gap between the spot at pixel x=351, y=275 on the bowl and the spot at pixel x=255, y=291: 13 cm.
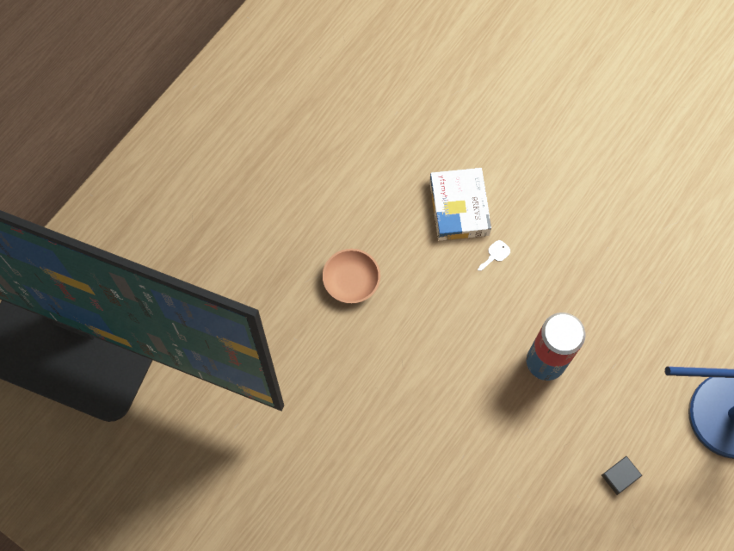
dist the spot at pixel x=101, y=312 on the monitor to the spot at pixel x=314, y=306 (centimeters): 34
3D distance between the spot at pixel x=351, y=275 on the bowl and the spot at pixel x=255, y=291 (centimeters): 13
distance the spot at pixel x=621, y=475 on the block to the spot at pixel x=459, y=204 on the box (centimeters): 41
